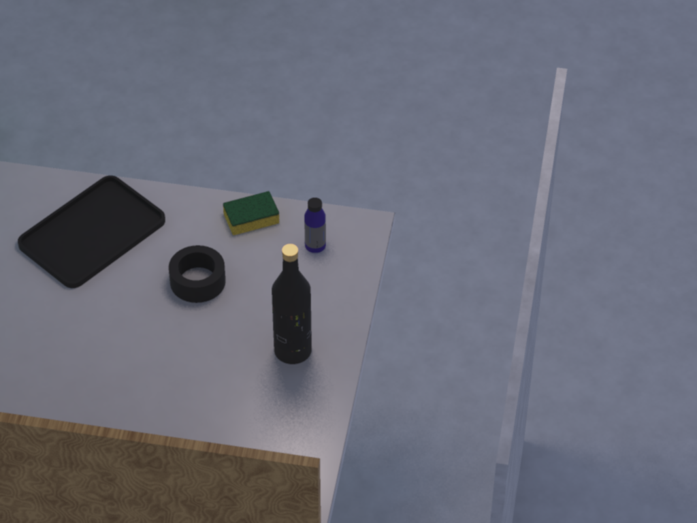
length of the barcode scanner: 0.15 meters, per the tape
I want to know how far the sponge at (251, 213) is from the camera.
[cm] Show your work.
True size ~ 11.0 cm
Opposite edges: (226, 219), (276, 206)
Size in the image = sqrt((276 - 226)**2 + (219 - 206)**2) = 52 px
Focal length ~ 2010 px
Depth = focal length * true size / size in the image = 2010 * 11.0 / 52 = 425.2 cm
